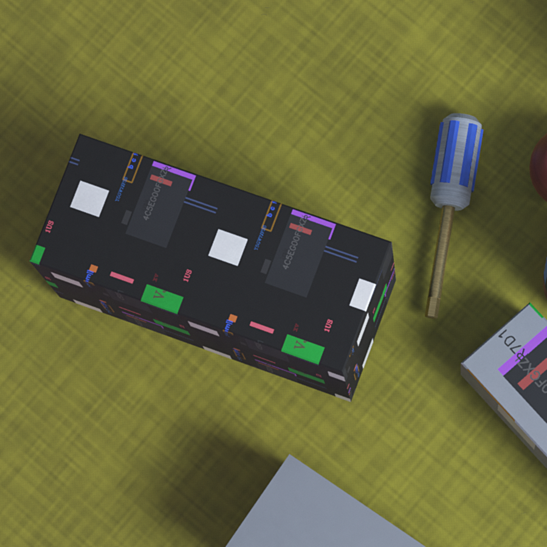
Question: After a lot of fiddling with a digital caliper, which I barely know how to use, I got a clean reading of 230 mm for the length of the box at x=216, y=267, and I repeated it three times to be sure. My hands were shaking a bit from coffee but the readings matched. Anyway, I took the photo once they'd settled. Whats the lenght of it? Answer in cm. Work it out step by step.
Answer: Actual size ~ 23.0 cm (your figure)
No estimate is needed, so the answer is 23.0 cm.
